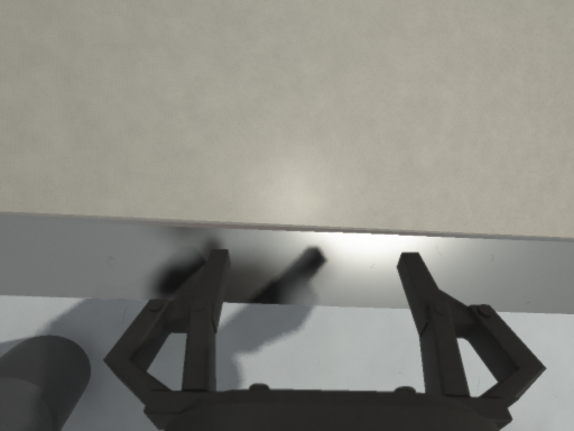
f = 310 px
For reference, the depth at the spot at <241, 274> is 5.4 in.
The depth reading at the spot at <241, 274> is 5.4 in.
